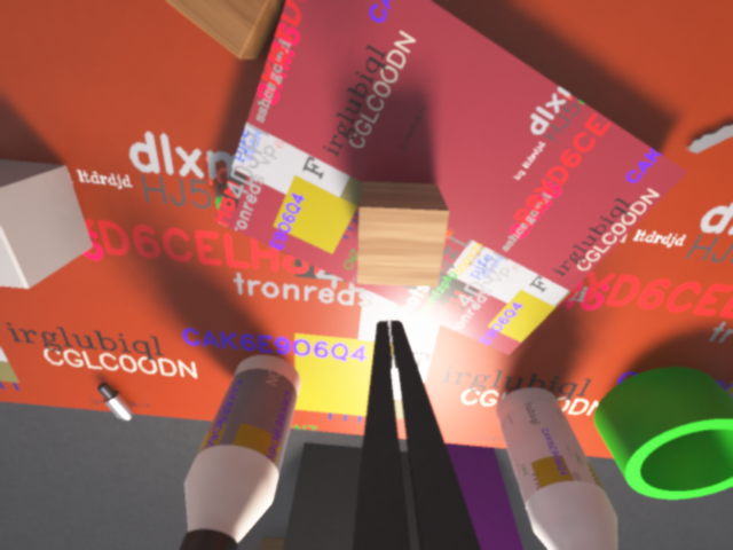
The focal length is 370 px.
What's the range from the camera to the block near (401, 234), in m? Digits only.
0.171
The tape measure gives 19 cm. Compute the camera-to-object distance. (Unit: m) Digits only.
0.19
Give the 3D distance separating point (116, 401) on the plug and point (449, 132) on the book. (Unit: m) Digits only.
0.375
